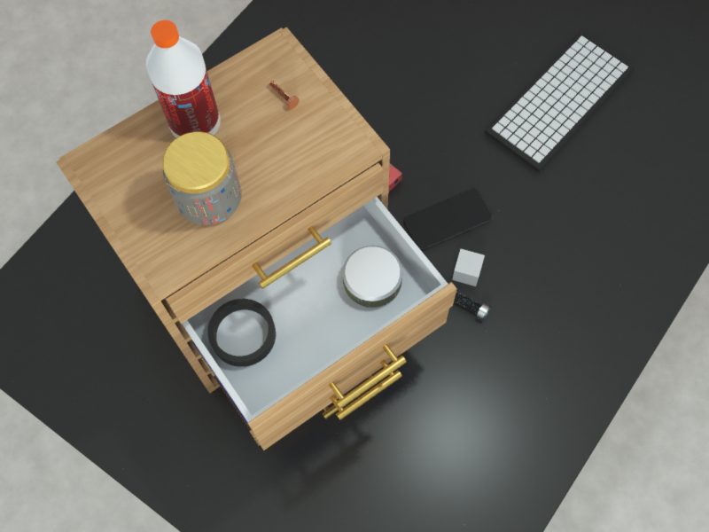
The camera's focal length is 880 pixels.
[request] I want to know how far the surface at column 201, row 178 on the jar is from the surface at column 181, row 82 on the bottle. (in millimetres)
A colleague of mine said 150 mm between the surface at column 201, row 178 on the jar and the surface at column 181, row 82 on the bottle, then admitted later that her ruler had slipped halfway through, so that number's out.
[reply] around 119 mm
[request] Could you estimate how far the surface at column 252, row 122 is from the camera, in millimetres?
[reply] around 1188 mm
